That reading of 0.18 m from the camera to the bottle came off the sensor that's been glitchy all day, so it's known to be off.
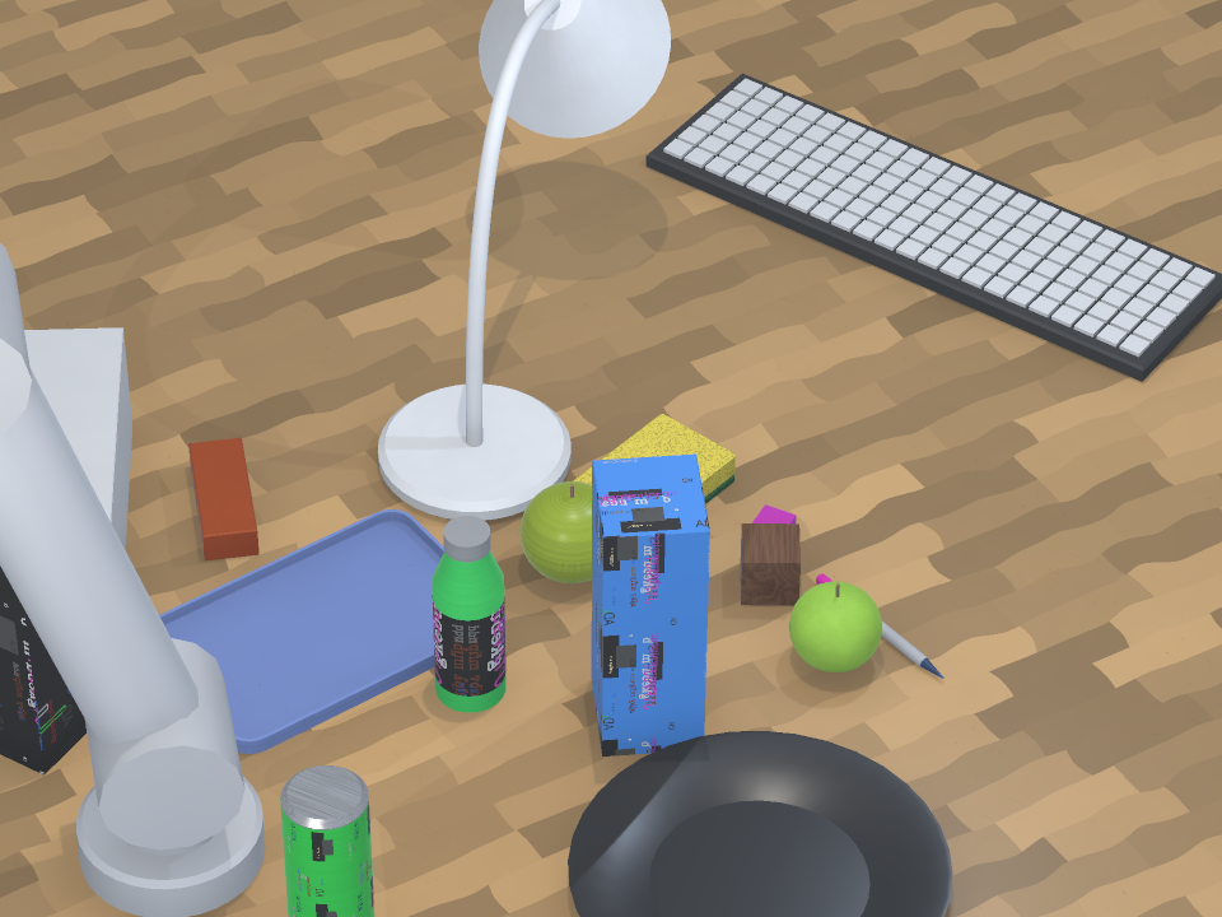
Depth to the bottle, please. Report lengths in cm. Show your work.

Physical span: about 4.6 cm
Opposite edges: (433, 615), (504, 613)
Span in pixels = sqrt((504 - 433)^2 + (615 - 613)^2) = 71 px
Focal length: about 4220 px
Distance from the camera = focal length * physical span / span in pixels = 4220 * 4.6 / 71 = 273.4 cm
